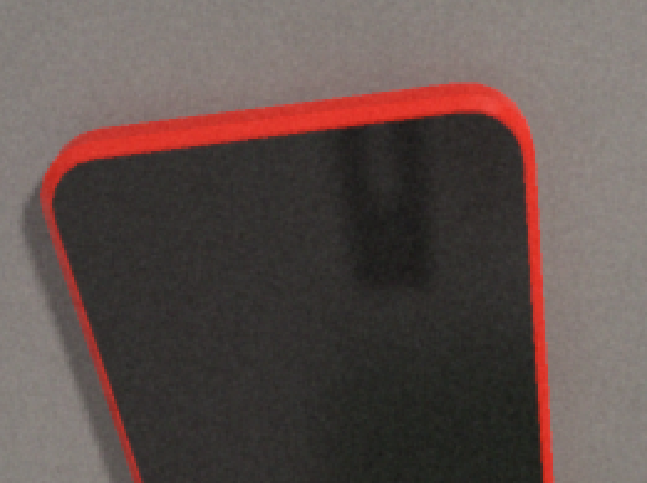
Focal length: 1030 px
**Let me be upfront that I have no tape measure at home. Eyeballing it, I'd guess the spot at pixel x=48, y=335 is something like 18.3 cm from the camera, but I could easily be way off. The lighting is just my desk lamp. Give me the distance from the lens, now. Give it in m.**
0.171 metres

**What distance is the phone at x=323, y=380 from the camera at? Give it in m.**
0.164 metres

